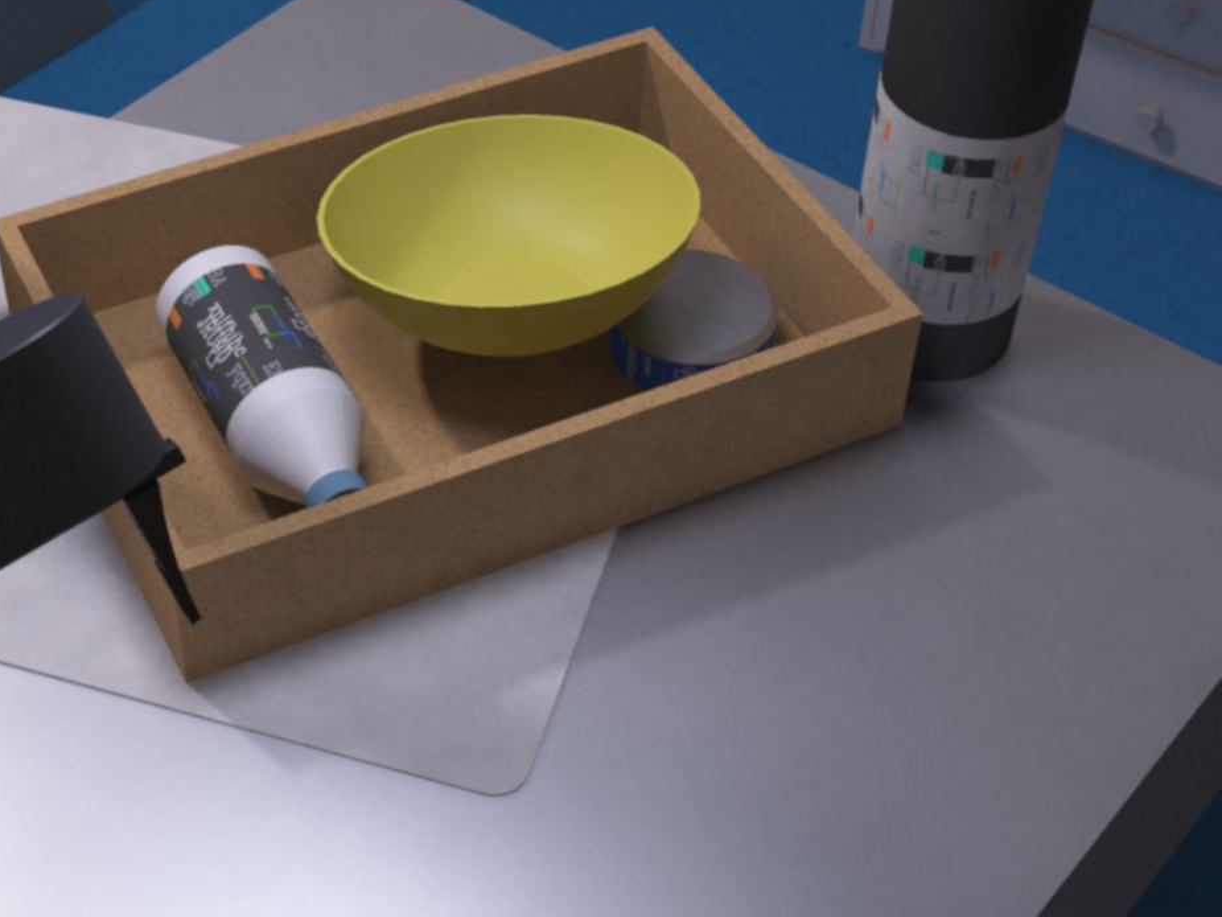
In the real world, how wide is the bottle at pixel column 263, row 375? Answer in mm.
63
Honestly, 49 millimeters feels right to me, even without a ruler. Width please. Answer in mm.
63
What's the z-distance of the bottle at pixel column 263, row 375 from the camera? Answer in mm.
1038
